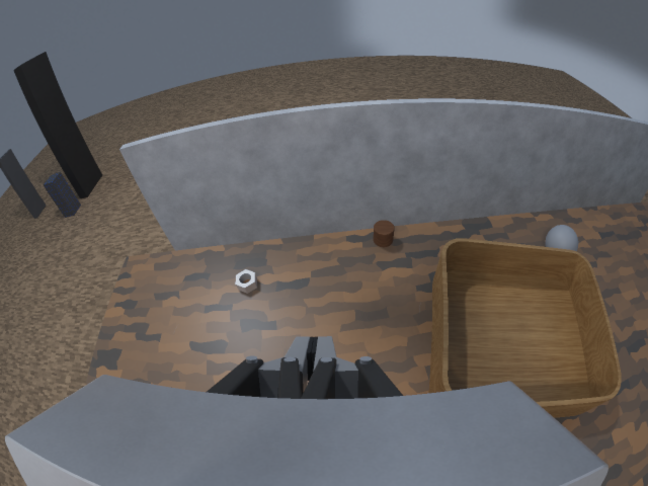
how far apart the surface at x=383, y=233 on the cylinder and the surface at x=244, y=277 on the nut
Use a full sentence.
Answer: The straight-line distance between the surface at x=383, y=233 on the cylinder and the surface at x=244, y=277 on the nut is 9.5 in.
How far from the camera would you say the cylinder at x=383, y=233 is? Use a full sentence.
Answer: Along the camera's viewing axis, the cylinder at x=383, y=233 is 20.1 in out.
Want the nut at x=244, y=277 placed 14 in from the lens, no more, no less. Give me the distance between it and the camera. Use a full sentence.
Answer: The distance from the camera to the nut at x=244, y=277 is 20 in.
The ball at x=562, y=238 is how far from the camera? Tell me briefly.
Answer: The depth of the ball at x=562, y=238 is 17 in.
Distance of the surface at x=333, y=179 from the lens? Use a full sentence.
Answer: The surface at x=333, y=179 has a depth from the camera of 27.6 in.
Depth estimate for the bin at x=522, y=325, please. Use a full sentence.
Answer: In camera coordinates, the bin at x=522, y=325 has a depth of 15.7 in.
